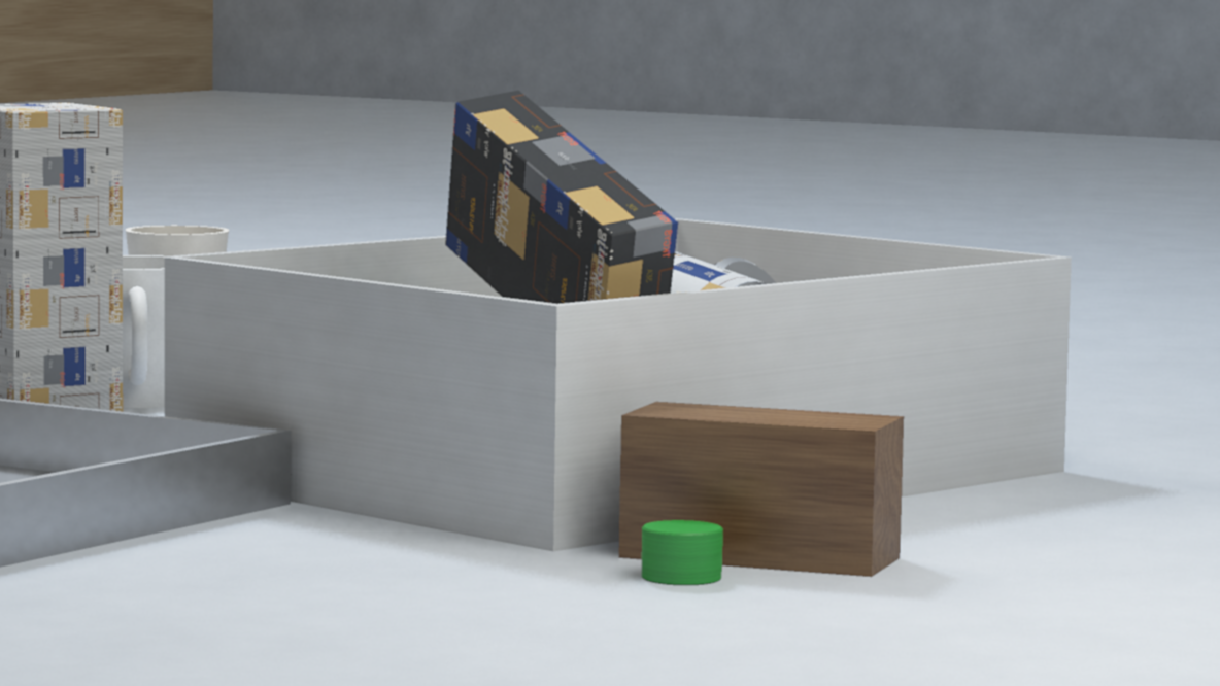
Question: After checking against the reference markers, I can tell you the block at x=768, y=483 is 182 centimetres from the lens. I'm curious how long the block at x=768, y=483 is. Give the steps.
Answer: Distance from the camera ≈ 182.0 cm (given)
Edge pixels: (621, 480), (900, 497)
Span in pixels = √((900 − 621)² + (497 − 480)²) = 280 px
Focal length ≈ 3810 px
Real span = distance from the camera × span in pixels ÷ focal length = 182.0 × 280 ÷ 3810 = 13.4 cm
